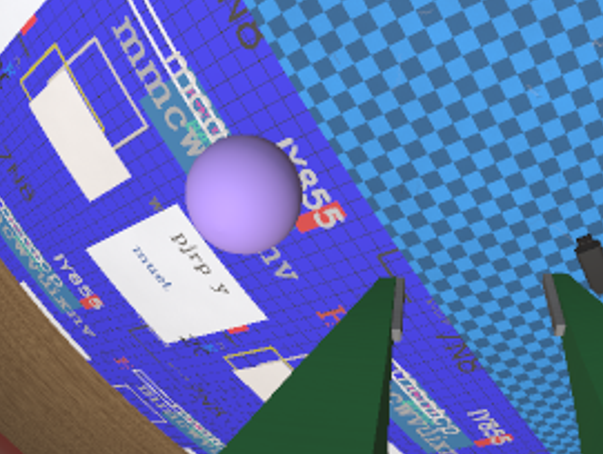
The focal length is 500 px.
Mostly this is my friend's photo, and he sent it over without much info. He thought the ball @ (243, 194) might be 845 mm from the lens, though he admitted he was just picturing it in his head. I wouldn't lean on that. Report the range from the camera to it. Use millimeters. 212 mm.
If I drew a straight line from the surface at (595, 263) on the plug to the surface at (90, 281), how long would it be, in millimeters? 357 mm.
